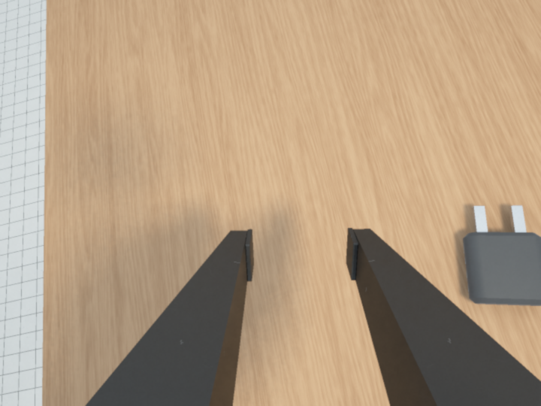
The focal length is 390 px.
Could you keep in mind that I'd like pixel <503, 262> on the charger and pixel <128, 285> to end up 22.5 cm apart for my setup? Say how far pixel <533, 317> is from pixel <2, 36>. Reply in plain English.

I get 207.8 cm.

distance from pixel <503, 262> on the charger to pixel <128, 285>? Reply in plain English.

Roughly 24.7 cm.

